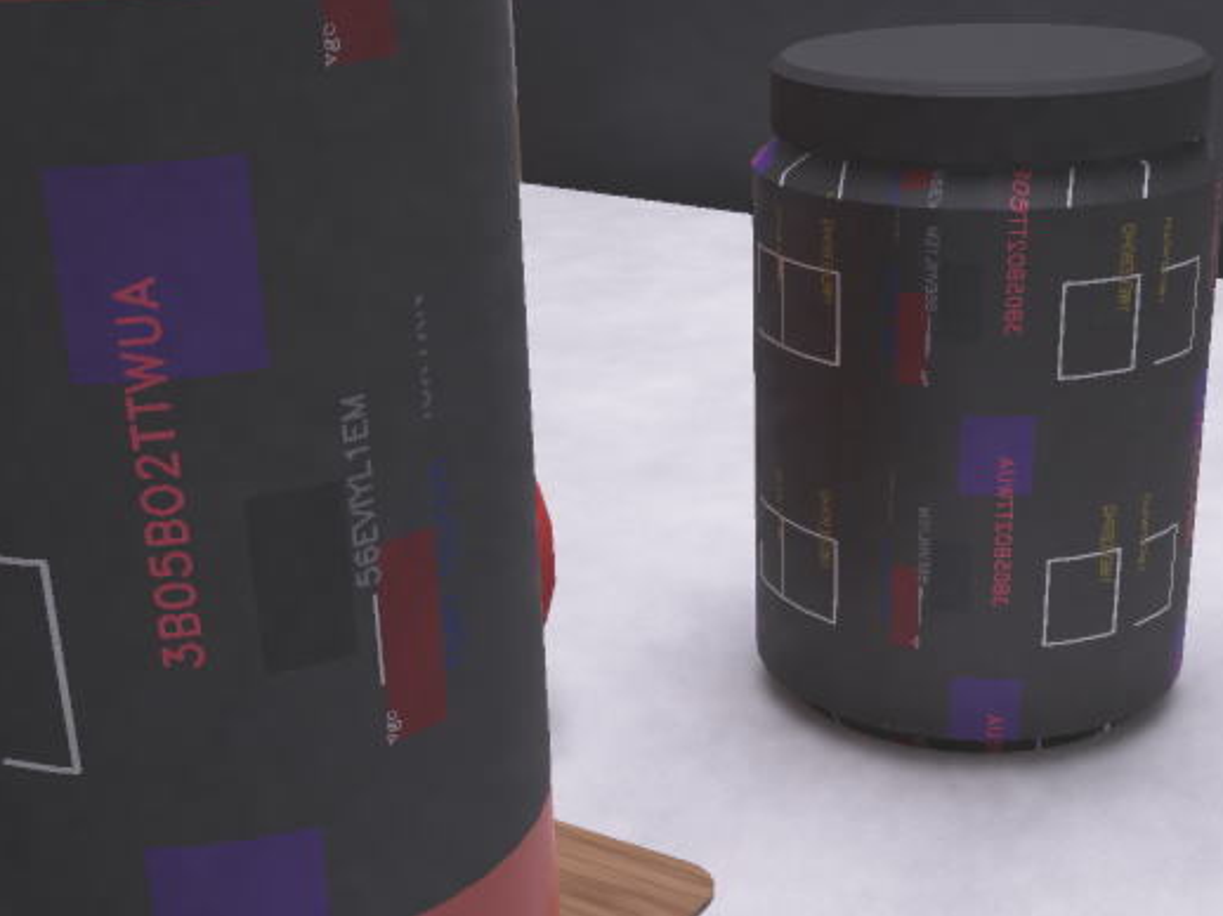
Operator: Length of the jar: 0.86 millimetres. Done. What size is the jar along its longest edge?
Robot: It looks closer to 140 millimetres, so I'd double-check that 0.86 millimetres.
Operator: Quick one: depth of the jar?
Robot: 319 millimetres
